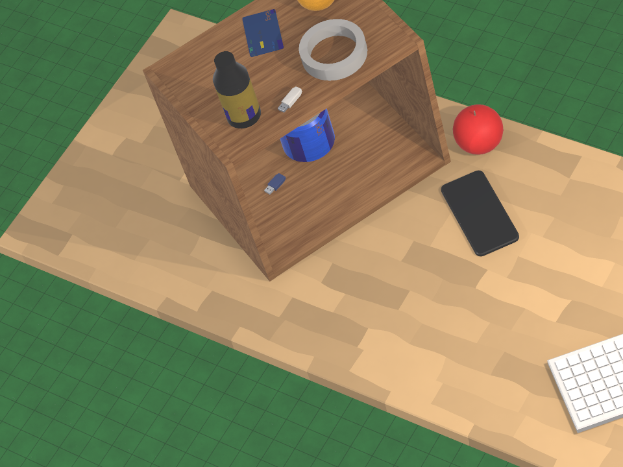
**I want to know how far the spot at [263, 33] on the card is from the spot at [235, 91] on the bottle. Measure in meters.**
0.2

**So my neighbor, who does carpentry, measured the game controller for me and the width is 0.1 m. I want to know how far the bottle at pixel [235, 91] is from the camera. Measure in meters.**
2.92

